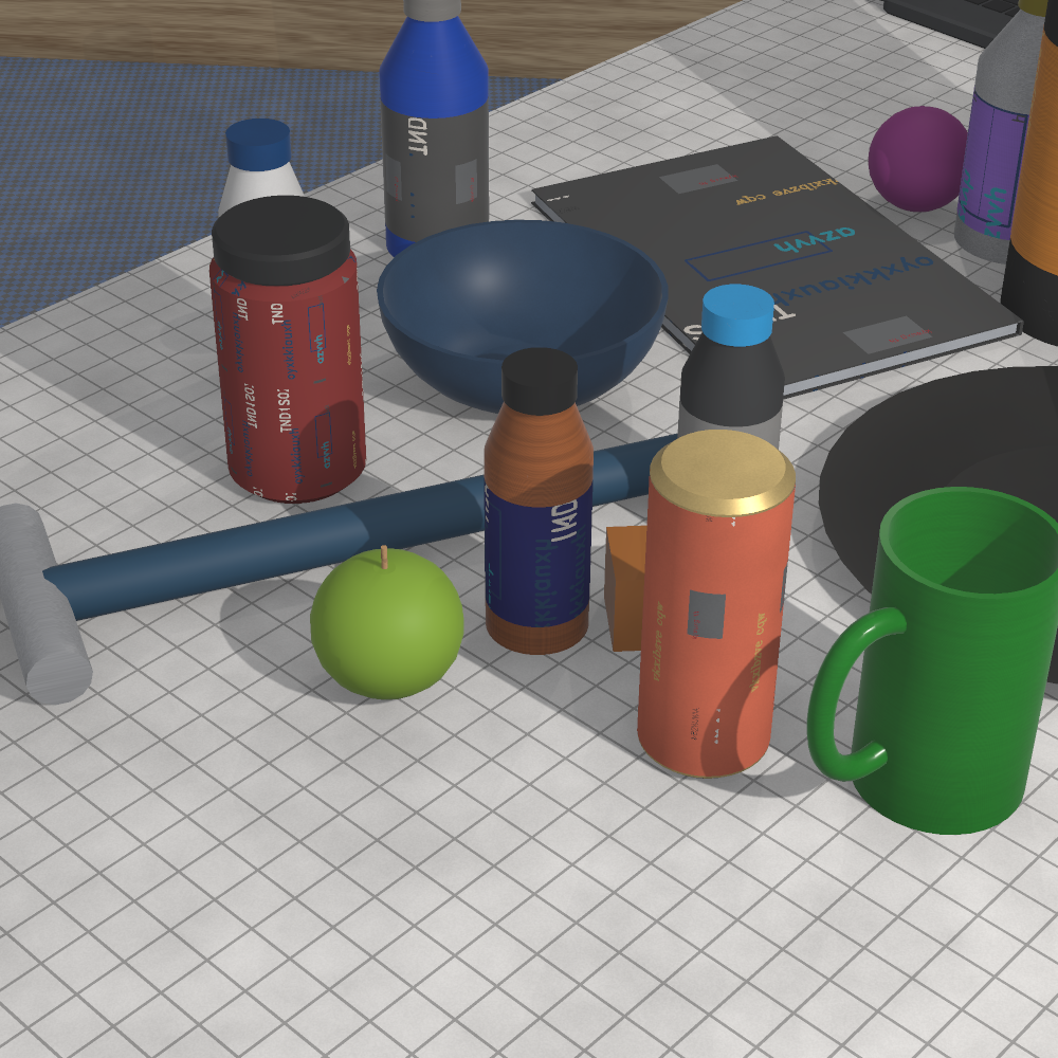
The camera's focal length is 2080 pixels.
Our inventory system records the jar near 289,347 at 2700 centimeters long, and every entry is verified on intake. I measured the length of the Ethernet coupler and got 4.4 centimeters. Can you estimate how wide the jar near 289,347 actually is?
6.3 centimeters.
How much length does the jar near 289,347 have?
2700 centimeters can't be right. It looks like about 13.9 centimeters.
